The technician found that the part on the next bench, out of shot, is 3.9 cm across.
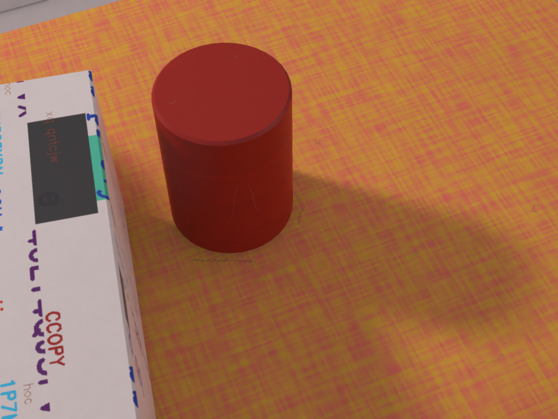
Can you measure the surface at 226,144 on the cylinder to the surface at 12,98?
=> About 6.7 cm
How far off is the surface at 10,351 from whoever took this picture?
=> About 24 cm
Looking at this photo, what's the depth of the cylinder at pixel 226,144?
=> About 29.5 cm
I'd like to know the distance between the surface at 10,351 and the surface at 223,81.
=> About 11.5 cm
